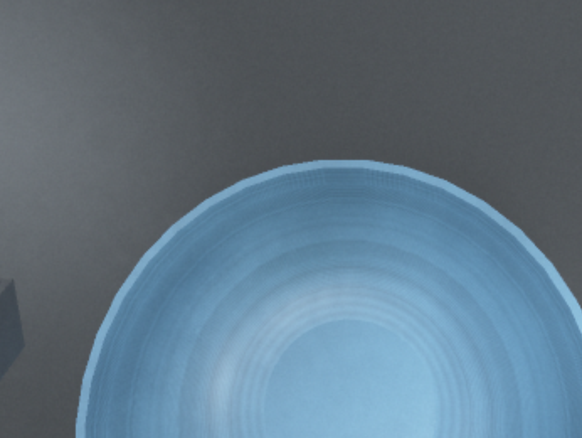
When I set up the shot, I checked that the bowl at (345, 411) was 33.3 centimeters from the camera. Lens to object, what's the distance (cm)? 33.3 centimeters
